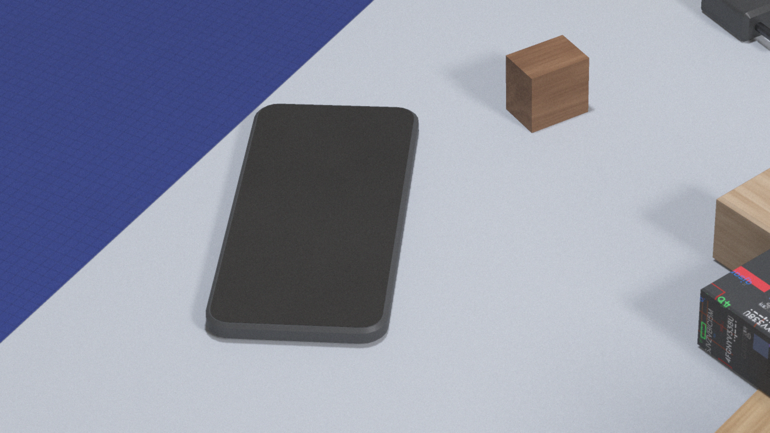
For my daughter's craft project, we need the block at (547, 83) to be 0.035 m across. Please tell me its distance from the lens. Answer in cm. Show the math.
True span ~ 3.9 cm
Opposite edges: (506, 98), (588, 68)
Span in the image = sqrt((588 - 506)**2 + (98 - 68)**2) = 87 px
Focal length ~ 2300 px
Distance = focal length * true span / span in the image = 2300 * 3.9 / 87 = 103.1 cm
